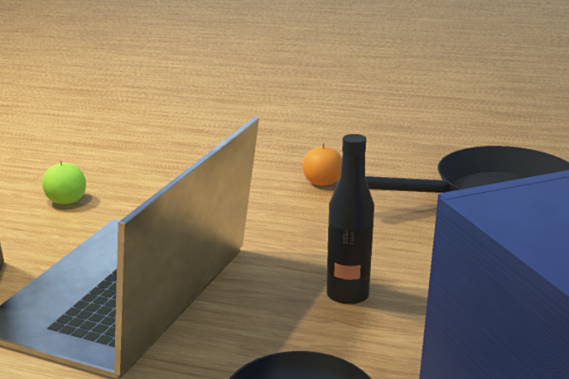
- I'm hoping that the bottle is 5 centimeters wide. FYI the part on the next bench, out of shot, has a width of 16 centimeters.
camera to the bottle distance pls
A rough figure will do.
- 102 centimeters, roughly.
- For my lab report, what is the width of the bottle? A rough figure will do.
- My estimate is 6 centimeters.
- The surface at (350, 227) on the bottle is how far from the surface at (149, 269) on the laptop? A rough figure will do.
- I get 27 centimeters.
